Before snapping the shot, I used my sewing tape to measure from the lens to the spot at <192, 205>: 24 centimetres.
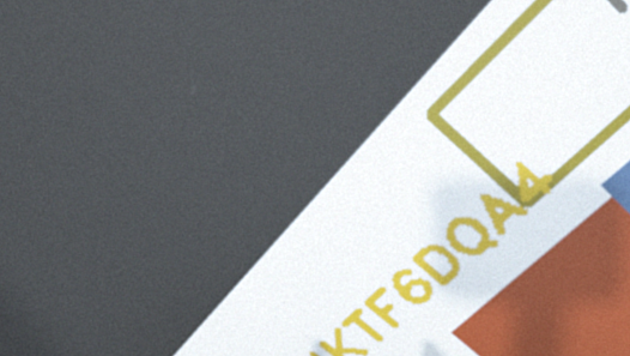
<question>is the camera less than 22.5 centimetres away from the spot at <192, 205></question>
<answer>No</answer>
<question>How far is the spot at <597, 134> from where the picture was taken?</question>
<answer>About 21.5 centimetres</answer>
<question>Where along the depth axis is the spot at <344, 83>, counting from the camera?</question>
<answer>About 21.8 centimetres</answer>
